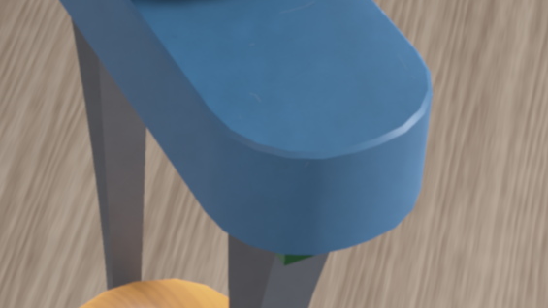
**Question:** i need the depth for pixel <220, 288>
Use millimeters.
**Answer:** 1670 mm.

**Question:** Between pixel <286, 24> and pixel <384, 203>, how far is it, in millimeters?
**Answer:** 38 mm.

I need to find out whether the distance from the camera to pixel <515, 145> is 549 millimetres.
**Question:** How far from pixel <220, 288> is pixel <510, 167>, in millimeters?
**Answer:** 299 mm.

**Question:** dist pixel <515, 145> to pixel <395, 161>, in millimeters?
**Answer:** 1475 mm.

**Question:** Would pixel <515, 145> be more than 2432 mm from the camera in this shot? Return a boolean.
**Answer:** False

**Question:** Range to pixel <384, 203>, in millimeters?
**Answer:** 356 mm.

